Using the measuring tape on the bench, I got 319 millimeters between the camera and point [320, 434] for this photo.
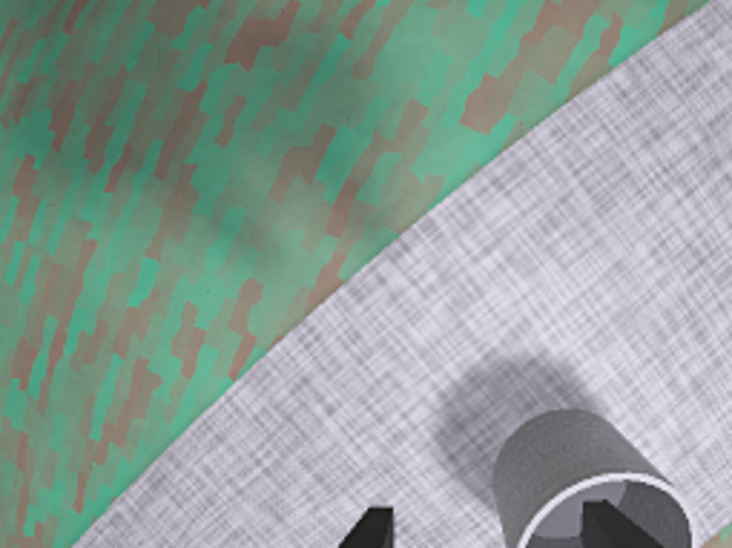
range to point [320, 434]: 319 millimeters.
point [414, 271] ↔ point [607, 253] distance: 108 millimeters.
